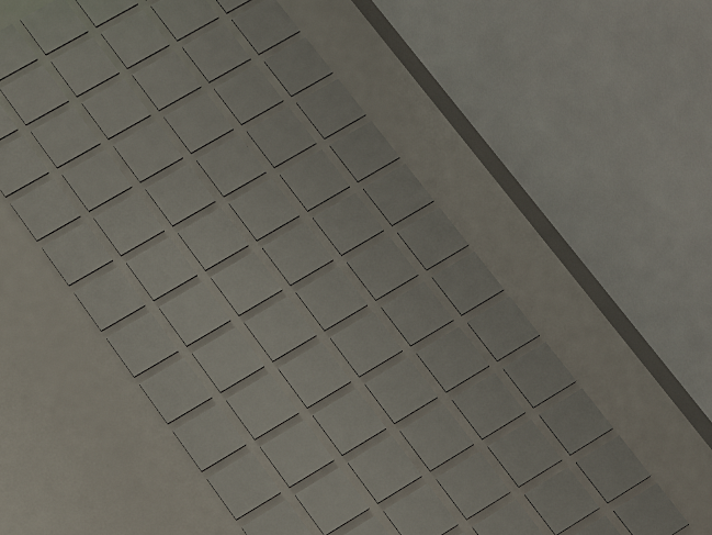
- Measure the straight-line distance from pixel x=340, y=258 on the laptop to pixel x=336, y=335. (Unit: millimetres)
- I'd say 27 millimetres.
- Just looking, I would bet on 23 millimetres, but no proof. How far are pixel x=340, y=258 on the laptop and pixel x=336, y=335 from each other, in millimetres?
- It's about 27 millimetres.
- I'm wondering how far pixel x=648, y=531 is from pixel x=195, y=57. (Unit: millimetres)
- Just about 215 millimetres.
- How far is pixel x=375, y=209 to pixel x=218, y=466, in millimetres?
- ~101 millimetres
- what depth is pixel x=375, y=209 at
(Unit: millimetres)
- It's about 1003 millimetres away.
